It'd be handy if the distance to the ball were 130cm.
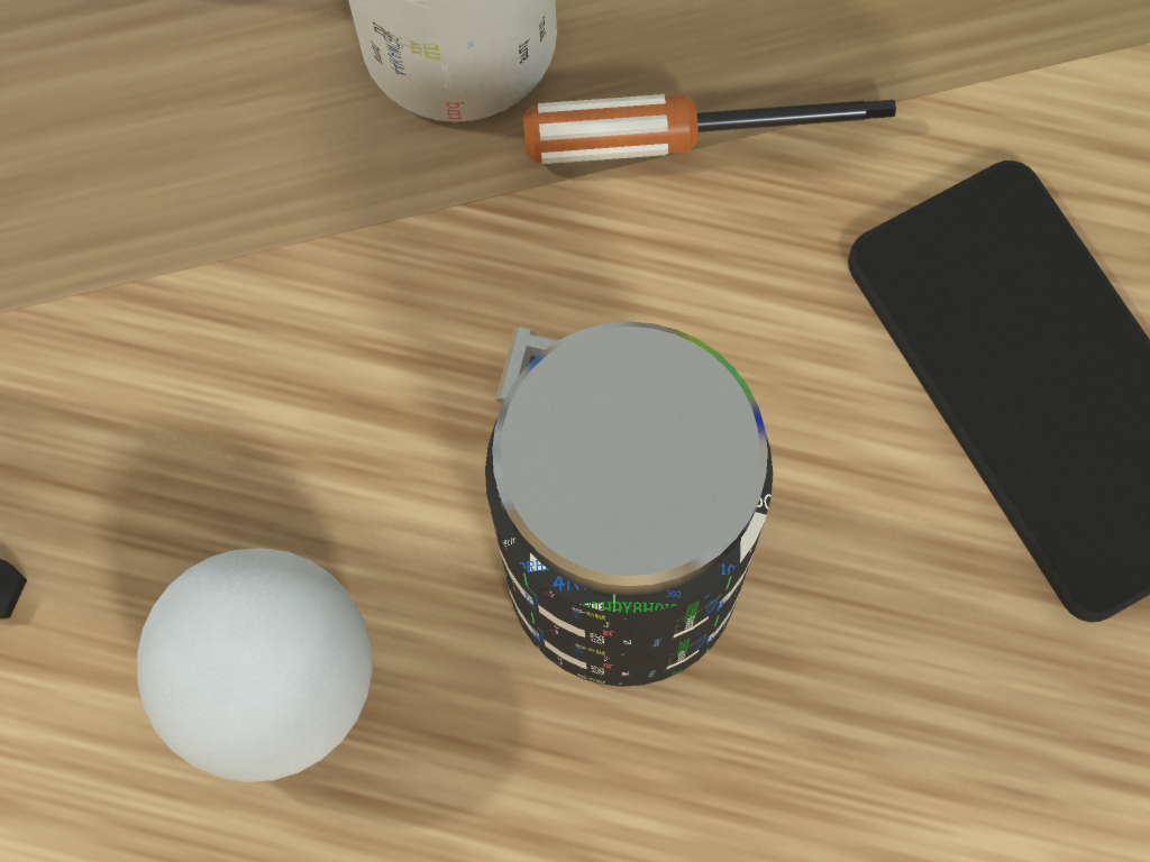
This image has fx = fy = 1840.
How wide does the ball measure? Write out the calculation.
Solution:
Depth ≈ 51.7 cm
Endpoints: (137, 665), (371, 665)
Span in pixels = 371 − 137 = 234 px
Real span = depth × span in pixels / focal length = 51.7 × 234 / 1840 = 6.6 cm
